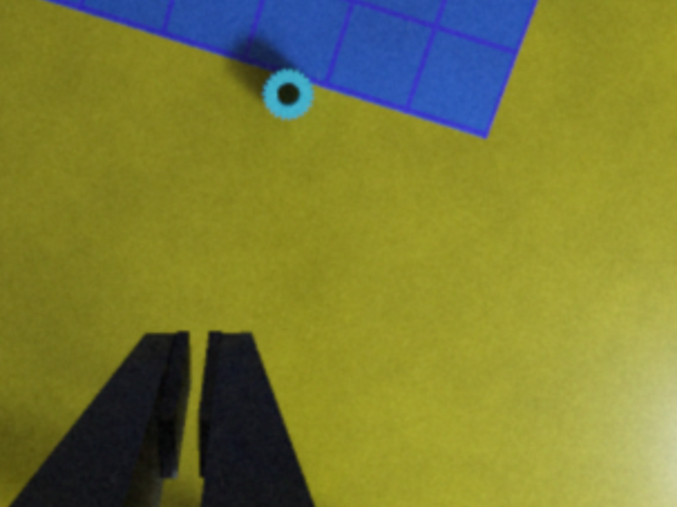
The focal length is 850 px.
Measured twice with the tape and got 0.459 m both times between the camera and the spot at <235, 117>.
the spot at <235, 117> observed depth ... 0.459 m
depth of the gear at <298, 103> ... 0.443 m
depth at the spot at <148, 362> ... 0.138 m
